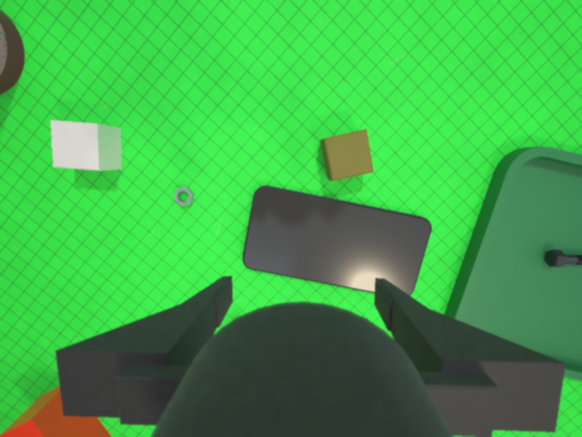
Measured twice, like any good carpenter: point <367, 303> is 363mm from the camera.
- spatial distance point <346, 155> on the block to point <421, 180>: 99mm.
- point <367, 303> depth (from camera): 363mm.
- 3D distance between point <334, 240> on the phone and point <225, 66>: 208mm.
